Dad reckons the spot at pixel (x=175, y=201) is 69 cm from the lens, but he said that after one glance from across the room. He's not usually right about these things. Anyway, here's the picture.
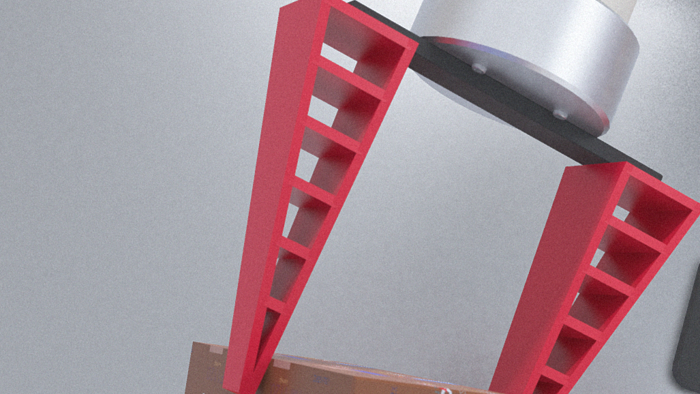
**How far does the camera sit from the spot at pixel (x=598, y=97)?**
48.2 cm.

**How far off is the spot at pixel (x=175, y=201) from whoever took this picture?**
74.9 cm.

